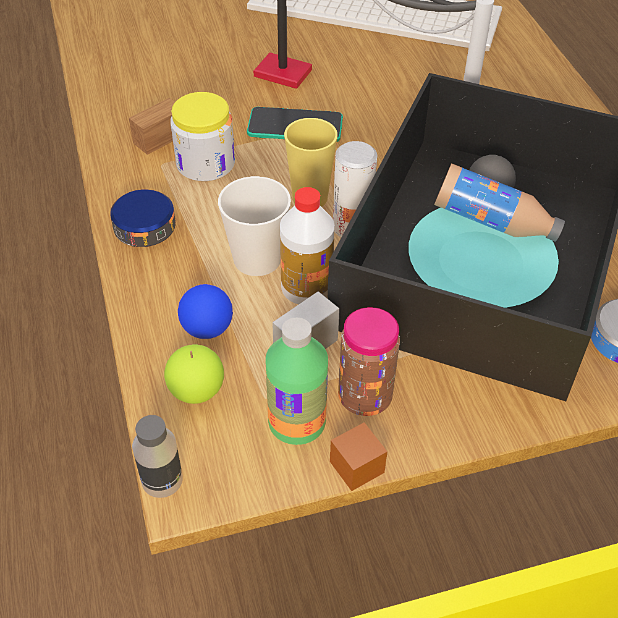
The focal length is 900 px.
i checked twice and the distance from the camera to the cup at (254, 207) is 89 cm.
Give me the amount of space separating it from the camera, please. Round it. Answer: 89 cm
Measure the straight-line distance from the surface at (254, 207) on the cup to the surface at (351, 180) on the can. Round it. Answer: 10 cm
